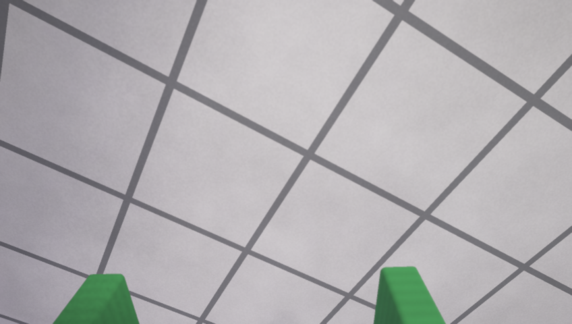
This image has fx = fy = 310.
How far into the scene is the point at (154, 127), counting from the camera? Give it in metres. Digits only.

0.112

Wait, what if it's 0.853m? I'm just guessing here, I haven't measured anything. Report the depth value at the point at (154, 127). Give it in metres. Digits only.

0.112

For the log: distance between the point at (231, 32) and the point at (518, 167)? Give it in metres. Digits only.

0.11

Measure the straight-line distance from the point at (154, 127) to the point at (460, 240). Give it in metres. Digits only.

0.128

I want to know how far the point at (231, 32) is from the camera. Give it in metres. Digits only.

0.096

